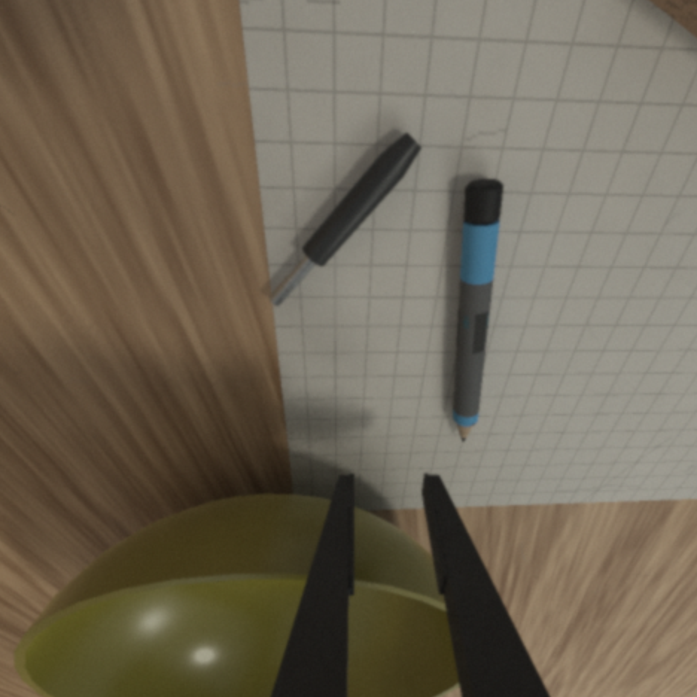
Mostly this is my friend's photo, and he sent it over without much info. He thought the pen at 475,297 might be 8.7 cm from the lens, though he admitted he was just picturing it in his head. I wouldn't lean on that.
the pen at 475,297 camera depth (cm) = 10.1
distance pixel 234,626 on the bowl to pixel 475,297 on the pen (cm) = 21.7
